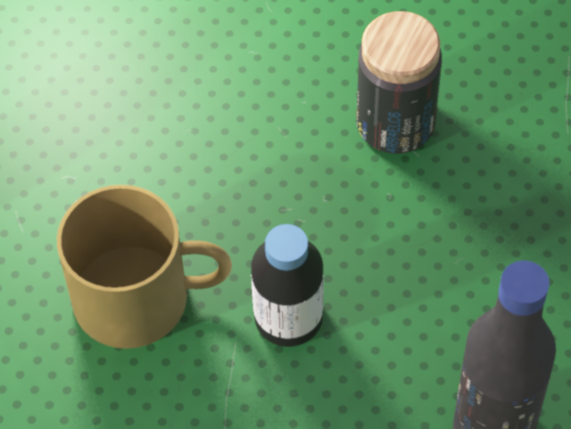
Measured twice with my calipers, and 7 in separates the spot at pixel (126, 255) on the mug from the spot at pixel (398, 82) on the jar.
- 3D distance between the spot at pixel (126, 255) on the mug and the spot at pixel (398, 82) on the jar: 7 in
